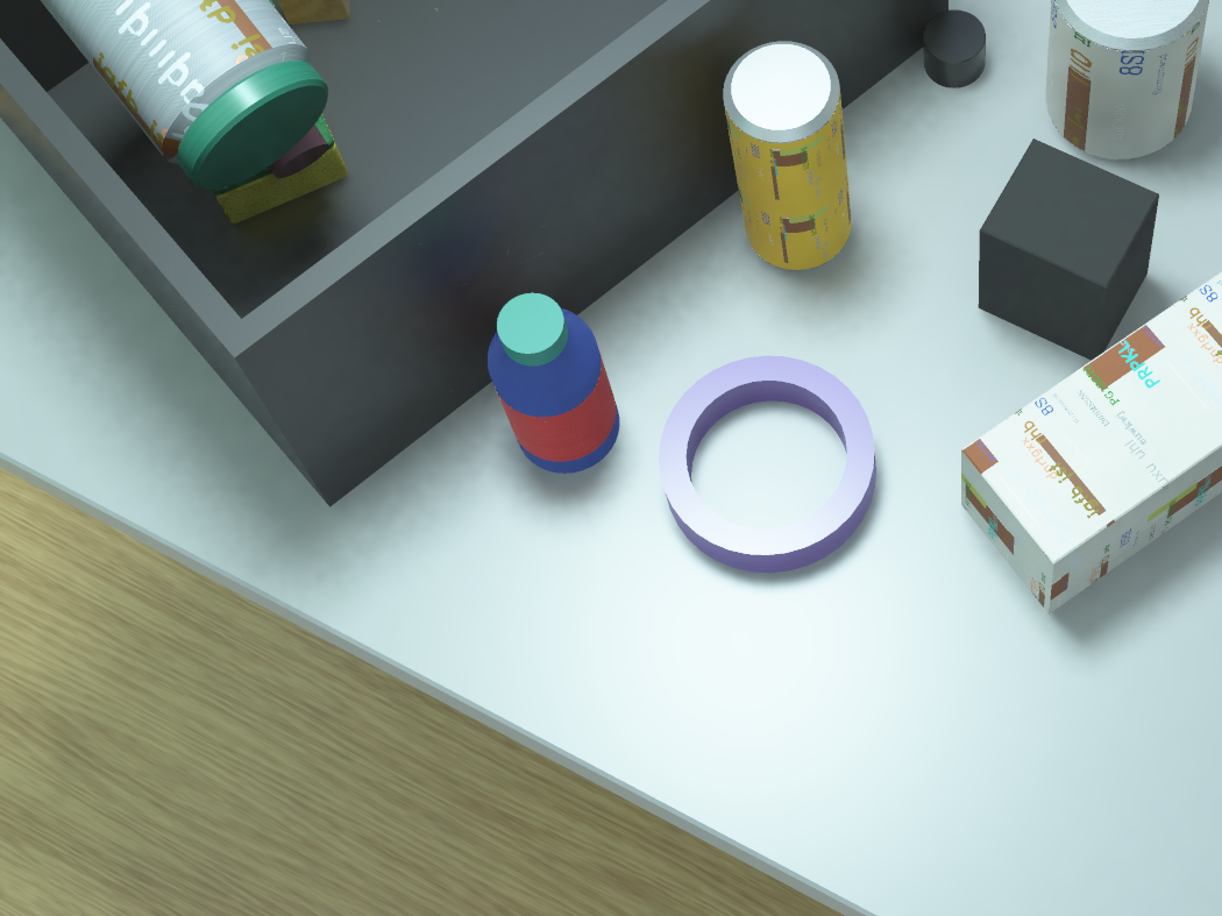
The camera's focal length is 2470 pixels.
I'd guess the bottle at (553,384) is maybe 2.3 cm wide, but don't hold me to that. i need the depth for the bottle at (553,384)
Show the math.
True span ≈ 4.9 cm
Endpoints: (502, 402), (602, 362)
Apparent span = sqrt((602 - 502)^2 + (402 - 362)^2) = 108 px
Distance = focal length * true span / apparent span = 2470 * 4.9 / 108 = 112.1 cm
